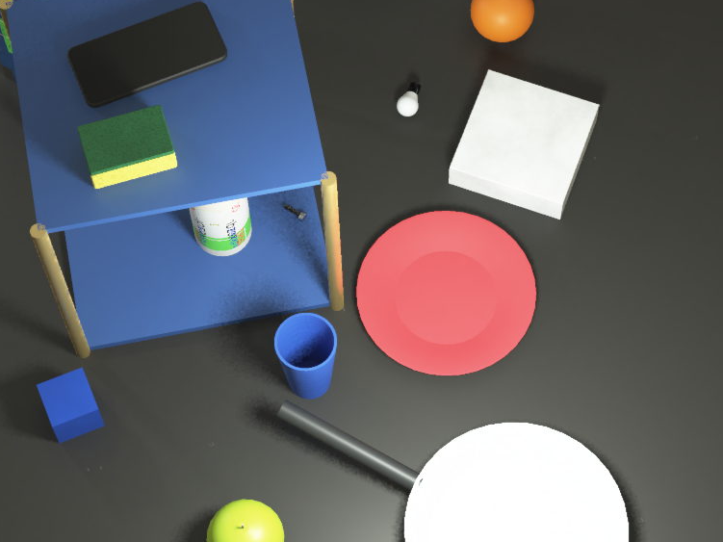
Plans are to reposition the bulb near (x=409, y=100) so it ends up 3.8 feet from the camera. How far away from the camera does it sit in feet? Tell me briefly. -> 8 feet from the camera.
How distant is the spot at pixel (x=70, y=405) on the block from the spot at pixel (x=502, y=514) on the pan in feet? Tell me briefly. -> Roughly 1.6 feet.
